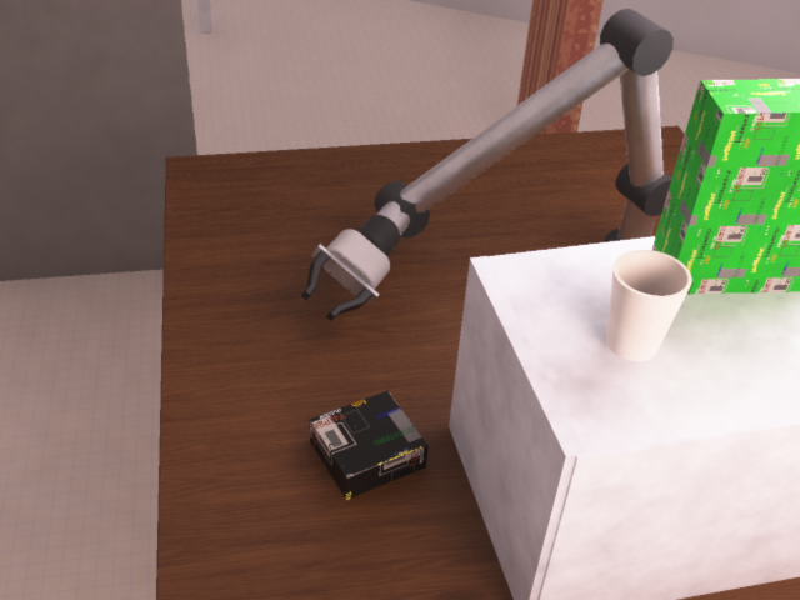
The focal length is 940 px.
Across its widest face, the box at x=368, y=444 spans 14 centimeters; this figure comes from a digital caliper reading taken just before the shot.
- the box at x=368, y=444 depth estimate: 135 centimeters
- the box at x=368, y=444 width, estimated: 14 centimeters
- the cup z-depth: 102 centimeters
